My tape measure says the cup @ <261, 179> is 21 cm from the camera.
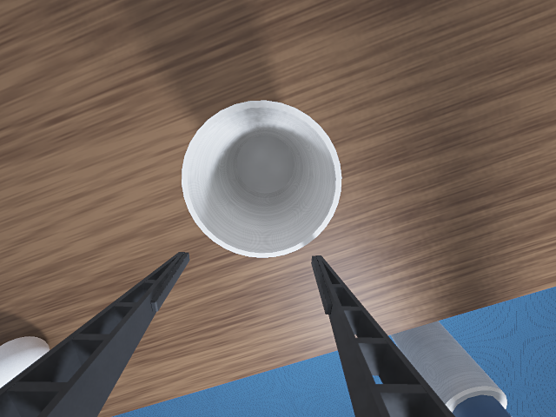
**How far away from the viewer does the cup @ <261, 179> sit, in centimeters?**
That's 21 cm.

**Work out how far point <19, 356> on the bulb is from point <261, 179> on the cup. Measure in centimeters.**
It comes to 30.9 cm.

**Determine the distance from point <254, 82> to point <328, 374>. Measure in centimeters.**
I get 178.9 cm.

